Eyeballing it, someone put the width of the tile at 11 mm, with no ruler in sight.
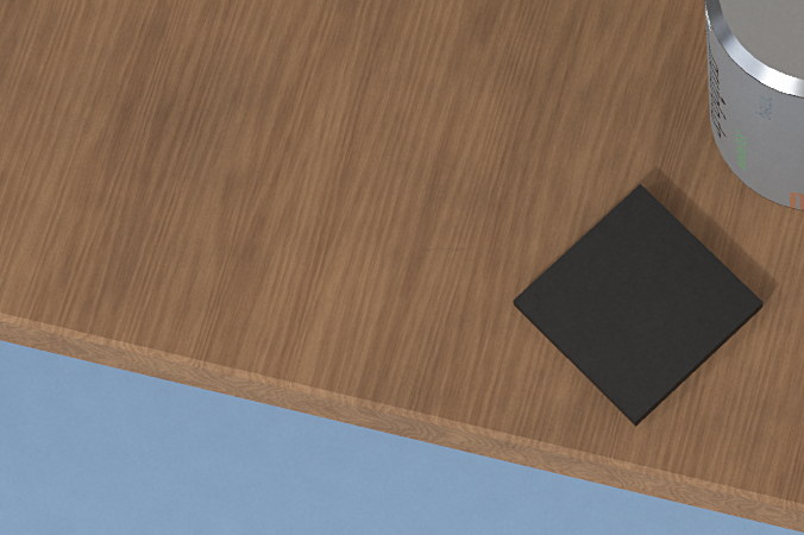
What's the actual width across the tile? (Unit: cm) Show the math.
Depth ≈ 119.1 cm
Opposite edges: (575, 366), (700, 241)
Apparent span = √((700 - 575)² + (366 - 241)²) = 177 px
Focal length ≈ 3630 px
Real span = depth · apparent span / focal length = 119.1 · 177 / 3630 = 5.8 cm
